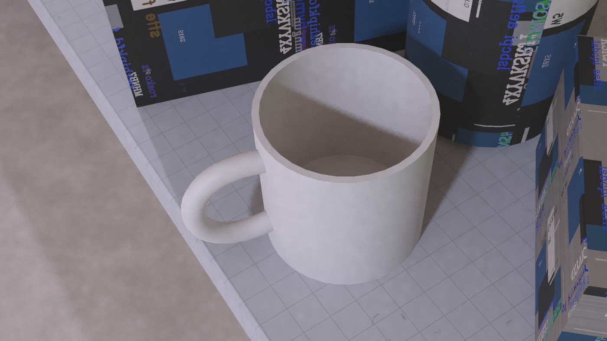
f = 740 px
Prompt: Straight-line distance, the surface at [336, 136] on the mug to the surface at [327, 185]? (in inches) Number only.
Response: 3.6

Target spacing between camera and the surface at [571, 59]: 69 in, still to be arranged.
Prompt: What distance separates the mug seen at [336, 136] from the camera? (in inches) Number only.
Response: 14.3

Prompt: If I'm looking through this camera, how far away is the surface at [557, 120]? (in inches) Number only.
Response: 12.9

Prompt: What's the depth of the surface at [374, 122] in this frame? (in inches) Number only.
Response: 13.8

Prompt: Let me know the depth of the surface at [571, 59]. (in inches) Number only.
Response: 12.4

